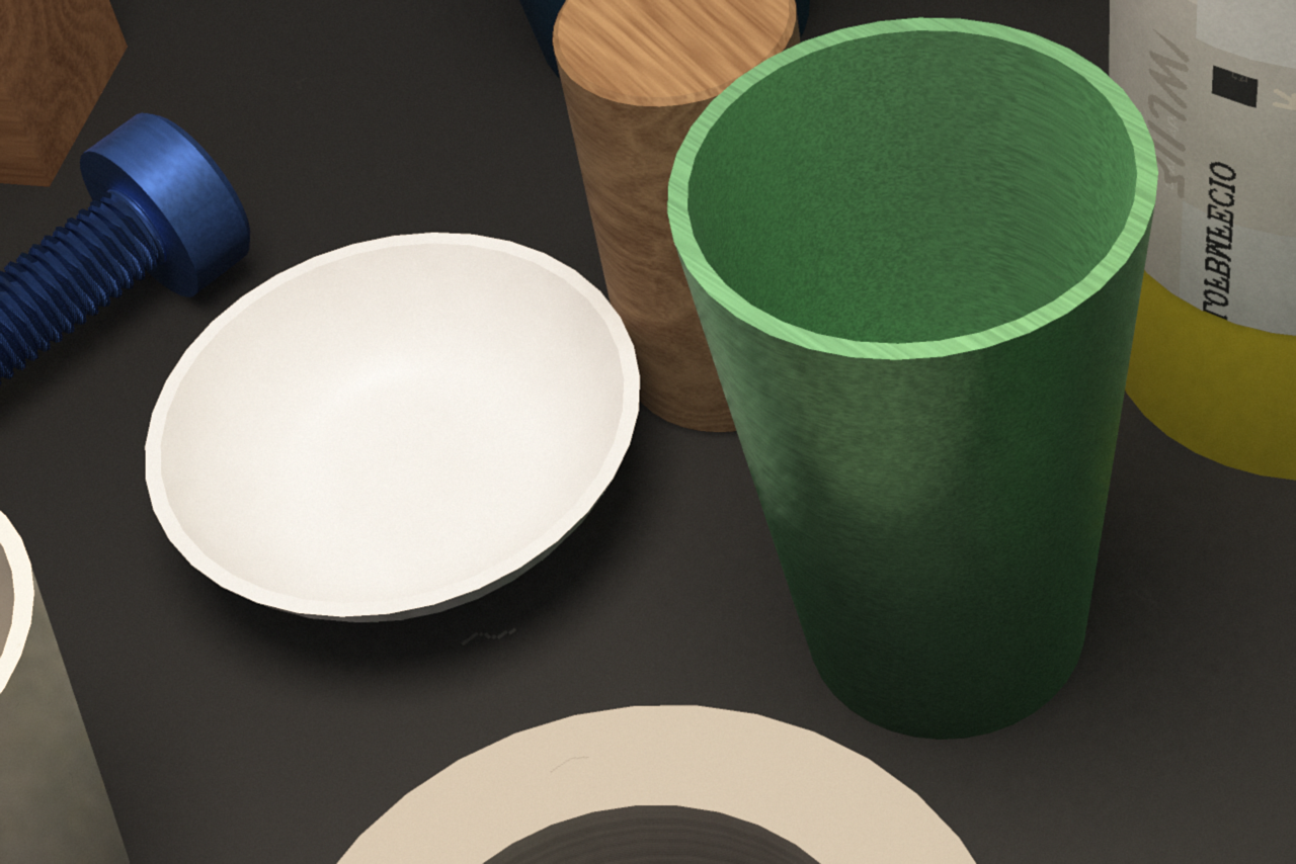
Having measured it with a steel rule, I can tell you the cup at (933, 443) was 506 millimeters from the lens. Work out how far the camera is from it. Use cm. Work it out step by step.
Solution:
Distance: about 50.6 cm (from the question)
There's nothing to calculate: the depth is 50.6 cm.
